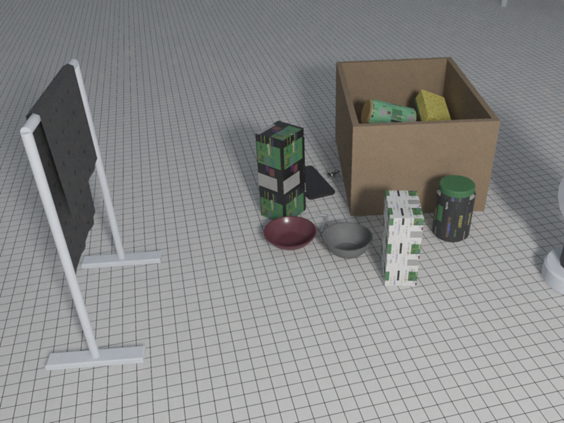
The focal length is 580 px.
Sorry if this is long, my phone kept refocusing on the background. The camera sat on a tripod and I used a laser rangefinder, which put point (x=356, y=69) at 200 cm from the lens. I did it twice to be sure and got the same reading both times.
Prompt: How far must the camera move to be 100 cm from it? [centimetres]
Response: 100 cm

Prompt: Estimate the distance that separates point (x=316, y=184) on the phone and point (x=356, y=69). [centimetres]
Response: Approx. 45.6 cm

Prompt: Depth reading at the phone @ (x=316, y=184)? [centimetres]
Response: Approx. 185.9 cm

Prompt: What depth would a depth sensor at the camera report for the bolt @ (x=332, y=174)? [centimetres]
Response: Approx. 189.3 cm

